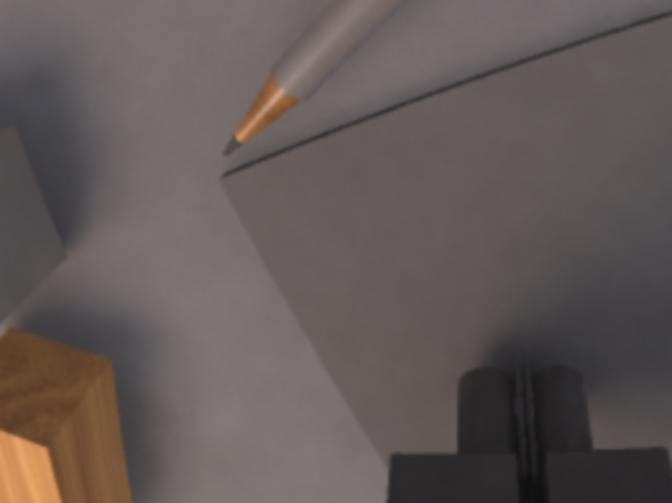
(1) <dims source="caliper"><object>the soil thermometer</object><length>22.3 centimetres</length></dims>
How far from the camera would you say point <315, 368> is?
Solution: The depth is 15.9 centimetres.
